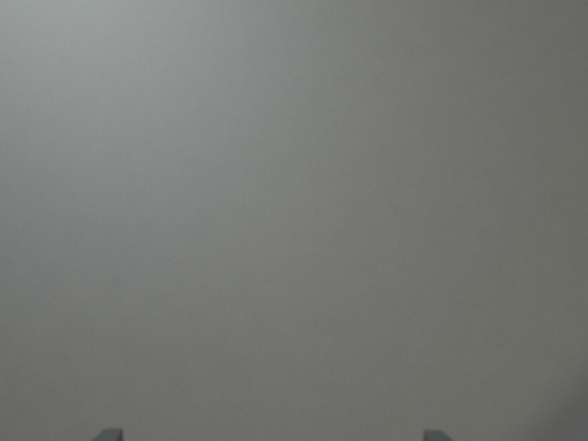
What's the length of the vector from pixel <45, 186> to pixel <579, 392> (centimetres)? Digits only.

16.3

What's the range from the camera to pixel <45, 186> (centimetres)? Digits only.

21.3

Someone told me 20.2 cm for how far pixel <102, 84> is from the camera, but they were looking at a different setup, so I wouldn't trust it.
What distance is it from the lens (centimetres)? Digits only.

21.9

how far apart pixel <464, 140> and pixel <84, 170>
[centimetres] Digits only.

11.5

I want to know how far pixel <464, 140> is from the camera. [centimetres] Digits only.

20.4

